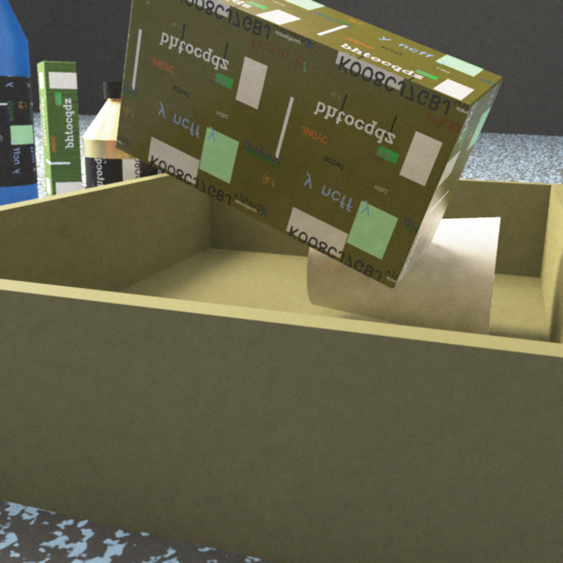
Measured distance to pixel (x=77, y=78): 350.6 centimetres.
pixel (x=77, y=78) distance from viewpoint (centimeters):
350.6
